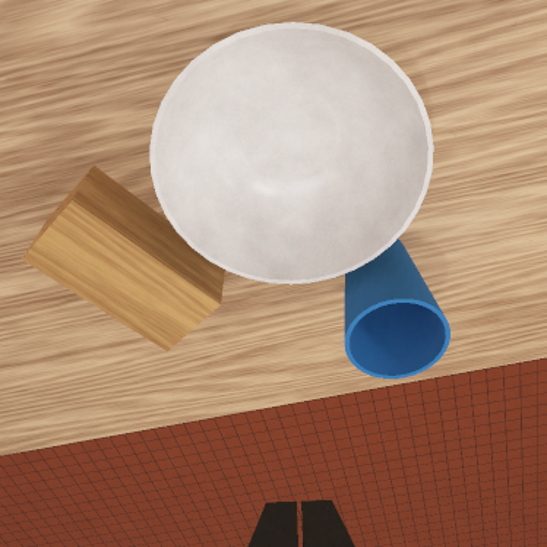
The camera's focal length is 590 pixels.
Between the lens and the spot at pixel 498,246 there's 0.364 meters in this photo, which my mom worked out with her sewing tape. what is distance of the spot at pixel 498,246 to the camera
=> 0.364 meters
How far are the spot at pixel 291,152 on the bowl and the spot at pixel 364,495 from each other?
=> around 1.568 meters
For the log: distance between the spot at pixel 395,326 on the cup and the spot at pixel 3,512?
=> around 1.759 meters
